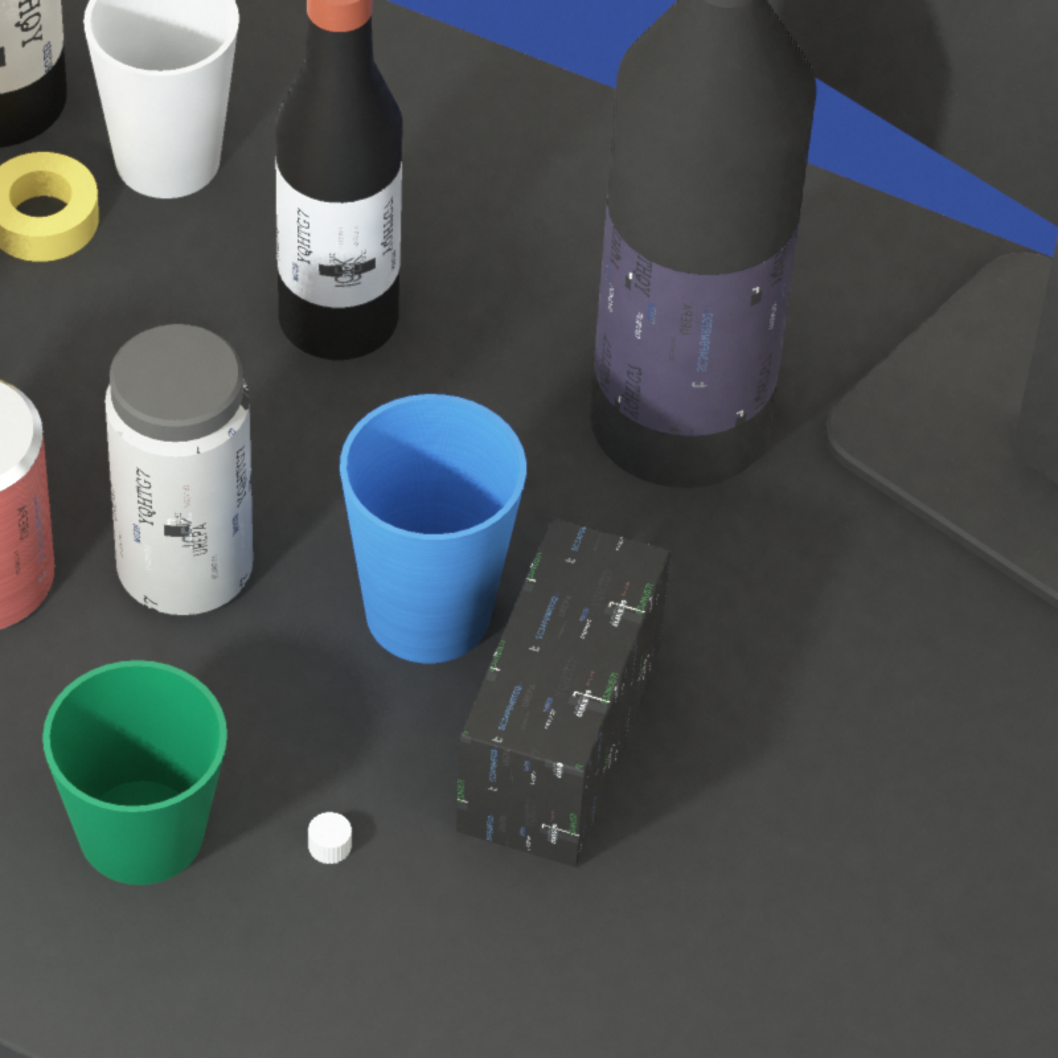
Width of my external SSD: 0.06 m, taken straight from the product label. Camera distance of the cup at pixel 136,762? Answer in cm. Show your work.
True size ~ 7.9 cm
Edge pixels: (44, 748), (213, 790)
Size in the image = sqrt((213 - 44)**2 + (790 - 748)**2) = 174 px
Focal length ~ 4090 px
Depth = focal length * true size / size in the image = 4090 * 7.9 / 174 = 185.7 cm
